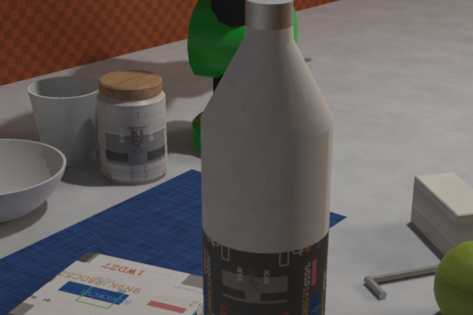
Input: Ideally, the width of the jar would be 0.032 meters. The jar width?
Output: 0.076 meters
